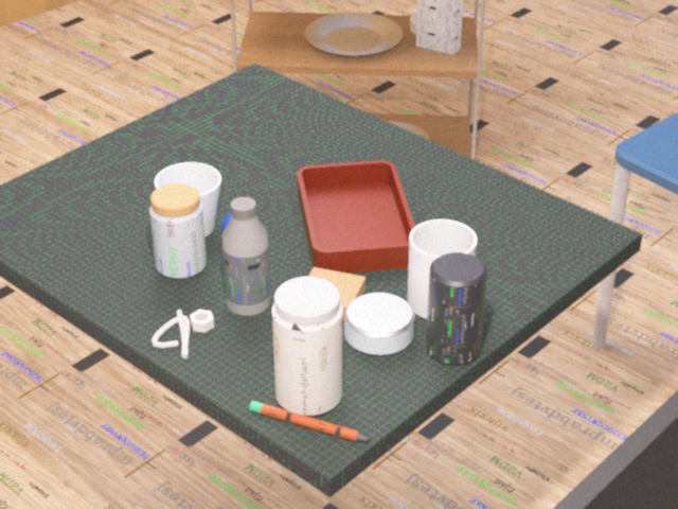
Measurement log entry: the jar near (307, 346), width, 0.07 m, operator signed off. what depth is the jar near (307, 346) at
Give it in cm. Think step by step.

True span ≈ 7.0 cm (given)
Opposite edges: (273, 346), (341, 346)
Span in the image = 341 − 273 = 68 px
Focal length ≈ 1310 px
Depth = focal length × true span ÷ span in the image = 1310 × 7.0 ÷ 68 = 134.9 cm
